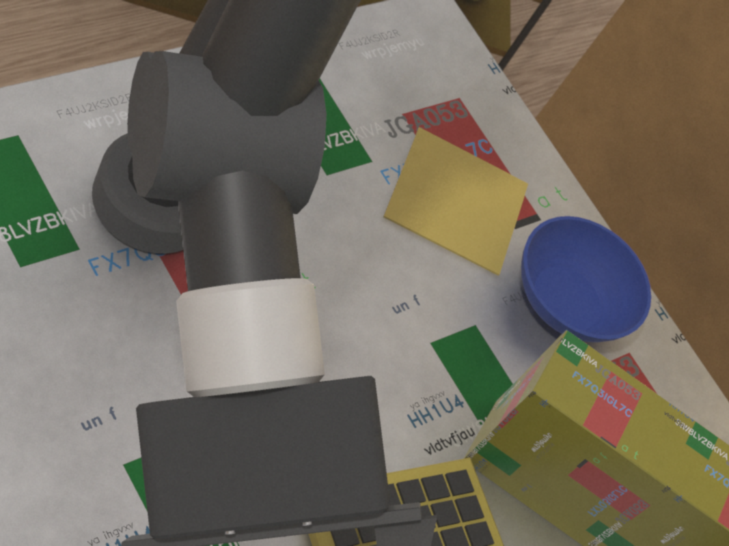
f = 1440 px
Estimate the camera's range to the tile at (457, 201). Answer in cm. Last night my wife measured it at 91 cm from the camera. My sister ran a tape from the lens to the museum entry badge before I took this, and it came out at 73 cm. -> 91 cm.
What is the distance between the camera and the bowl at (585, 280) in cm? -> Around 91 cm.
